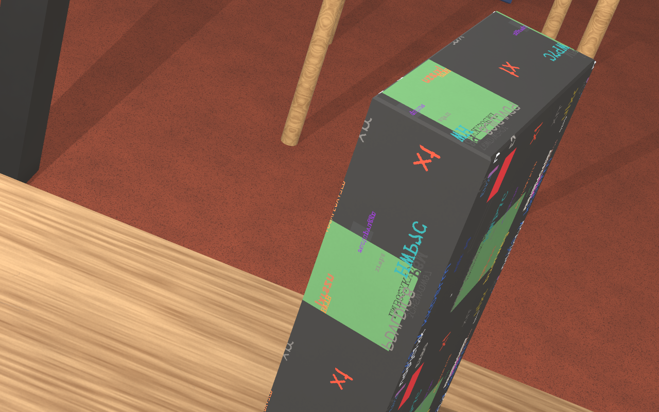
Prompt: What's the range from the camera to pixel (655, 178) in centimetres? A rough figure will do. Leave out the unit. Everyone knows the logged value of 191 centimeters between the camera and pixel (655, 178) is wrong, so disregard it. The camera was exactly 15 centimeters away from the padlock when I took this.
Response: 230

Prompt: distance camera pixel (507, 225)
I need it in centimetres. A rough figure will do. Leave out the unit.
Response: 43

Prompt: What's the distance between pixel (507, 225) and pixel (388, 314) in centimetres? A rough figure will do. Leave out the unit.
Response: 7

